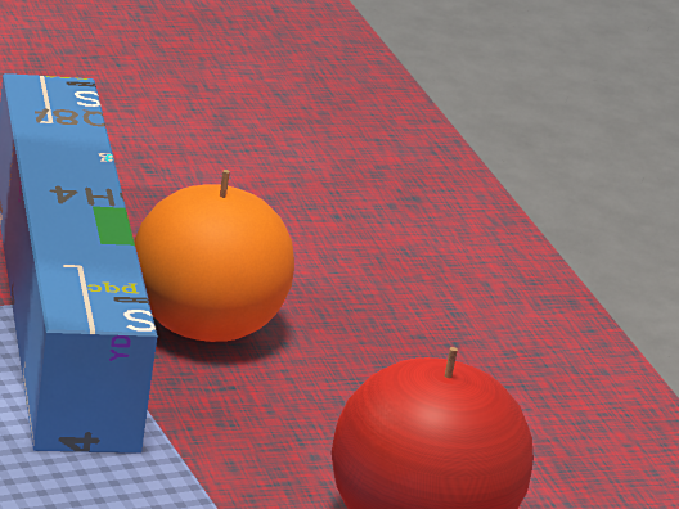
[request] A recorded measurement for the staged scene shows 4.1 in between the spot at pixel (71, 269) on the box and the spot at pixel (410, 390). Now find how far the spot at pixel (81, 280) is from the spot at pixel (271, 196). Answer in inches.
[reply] 6.2
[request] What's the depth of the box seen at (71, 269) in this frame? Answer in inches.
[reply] 25.3
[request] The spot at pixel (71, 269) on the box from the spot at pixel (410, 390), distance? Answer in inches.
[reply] 4.1
